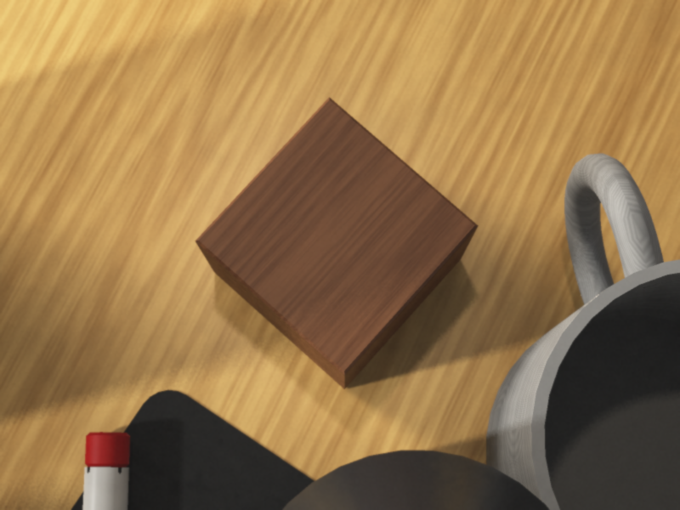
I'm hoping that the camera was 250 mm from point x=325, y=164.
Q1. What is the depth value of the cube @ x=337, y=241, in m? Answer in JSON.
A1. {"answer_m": 0.34}

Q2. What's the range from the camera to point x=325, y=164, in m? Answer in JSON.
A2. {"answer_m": 0.344}

